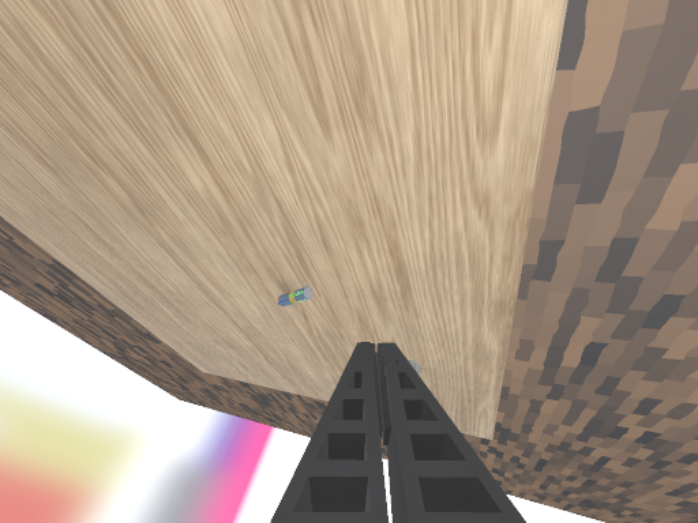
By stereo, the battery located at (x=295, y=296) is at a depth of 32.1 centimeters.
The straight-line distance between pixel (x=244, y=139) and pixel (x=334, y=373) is 36.8 centimeters.
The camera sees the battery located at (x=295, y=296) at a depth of 32.1 centimeters.
